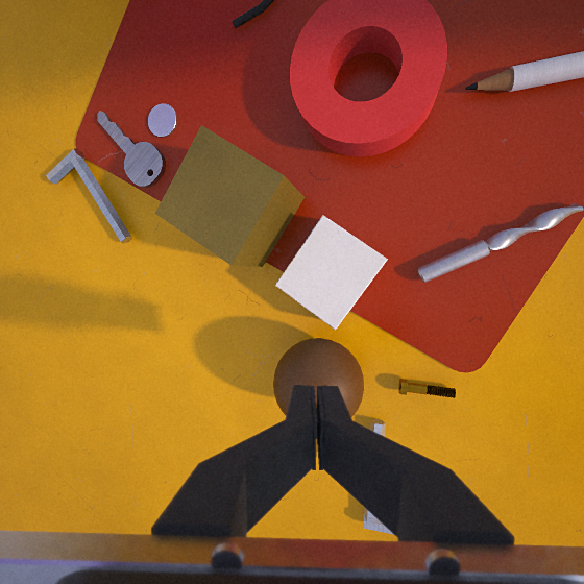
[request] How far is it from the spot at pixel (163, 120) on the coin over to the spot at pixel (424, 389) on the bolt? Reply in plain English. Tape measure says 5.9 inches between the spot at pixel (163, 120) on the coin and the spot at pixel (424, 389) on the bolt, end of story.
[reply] According to the information above, 5.9 inches.
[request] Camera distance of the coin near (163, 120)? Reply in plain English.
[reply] The depth is 5.8 inches.
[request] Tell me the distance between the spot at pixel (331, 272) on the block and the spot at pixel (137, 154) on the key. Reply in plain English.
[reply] 3.9 inches
